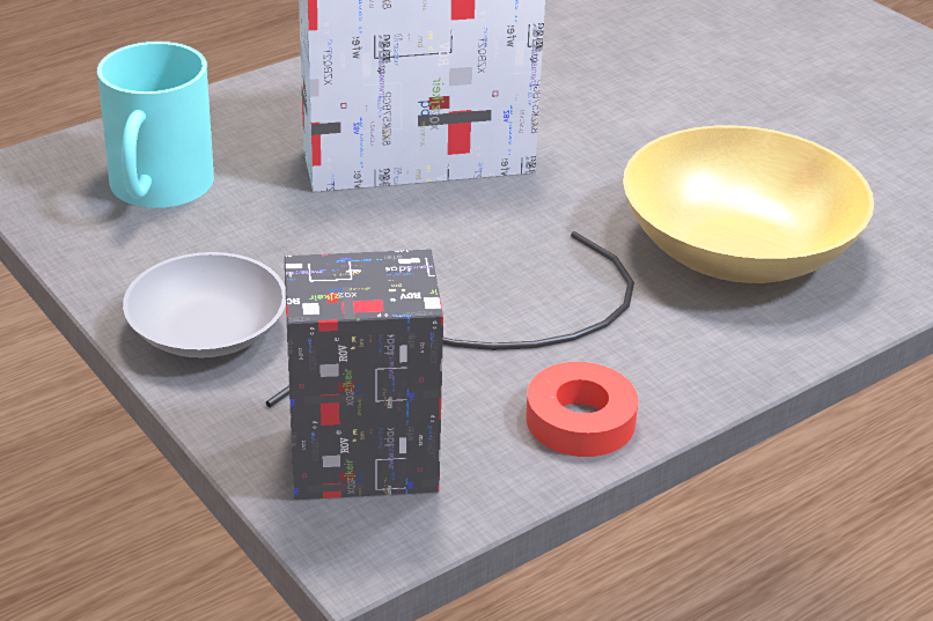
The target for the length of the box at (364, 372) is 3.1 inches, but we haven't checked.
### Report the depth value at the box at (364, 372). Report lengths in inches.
36.2

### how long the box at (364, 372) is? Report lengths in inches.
5.6

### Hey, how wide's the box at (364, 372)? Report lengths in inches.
3.3

